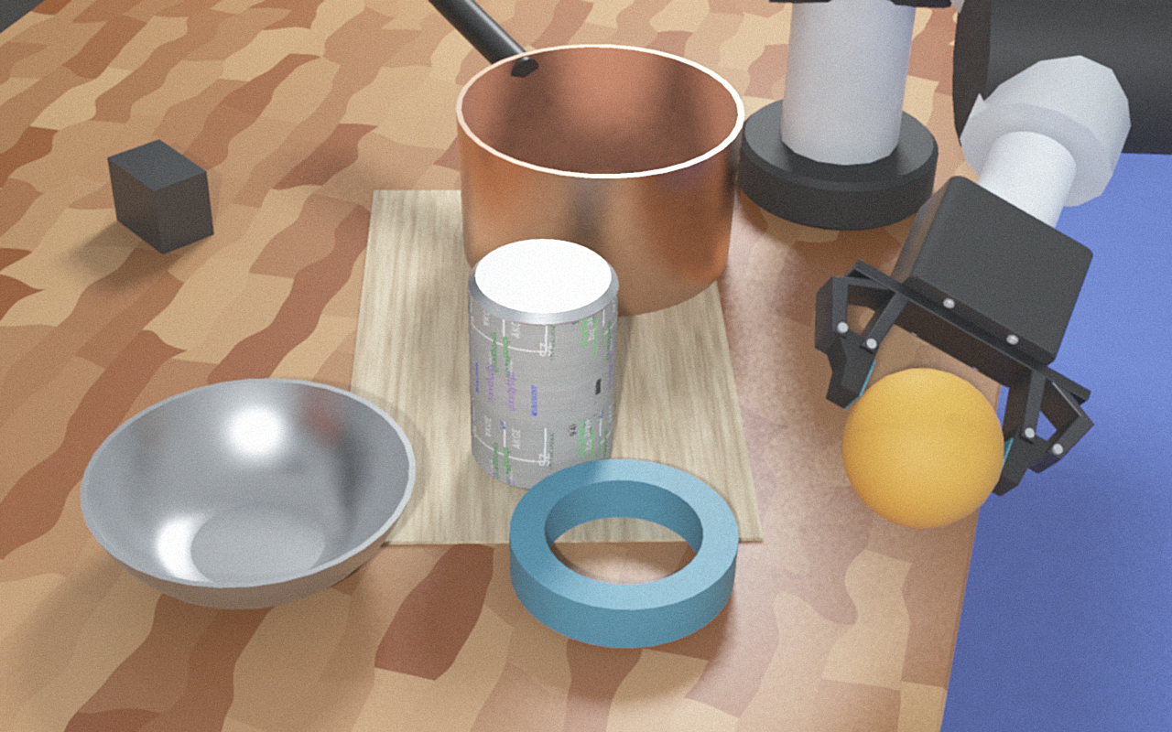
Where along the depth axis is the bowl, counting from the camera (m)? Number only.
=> 0.891
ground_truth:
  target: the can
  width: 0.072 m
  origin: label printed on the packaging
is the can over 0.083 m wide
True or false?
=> false
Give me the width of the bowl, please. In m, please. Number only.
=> 0.154
